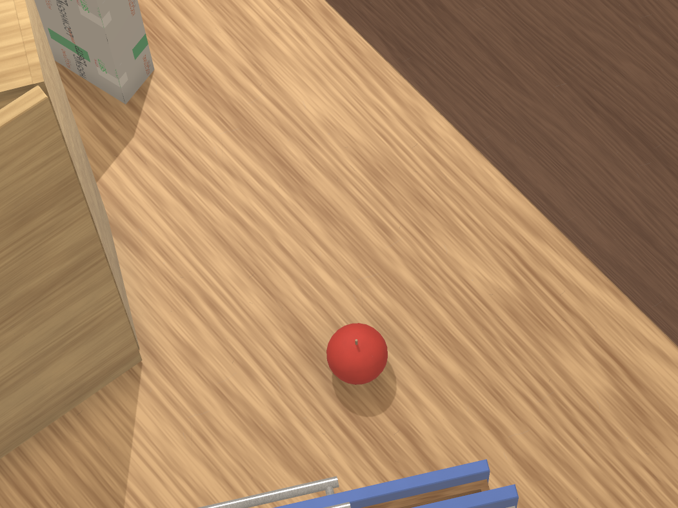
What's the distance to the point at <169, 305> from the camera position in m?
Its depth is about 2 metres.

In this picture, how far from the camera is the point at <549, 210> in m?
Its depth is about 2.8 metres.

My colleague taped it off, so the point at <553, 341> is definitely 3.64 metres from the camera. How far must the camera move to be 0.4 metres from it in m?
It works out to 3.24 metres.

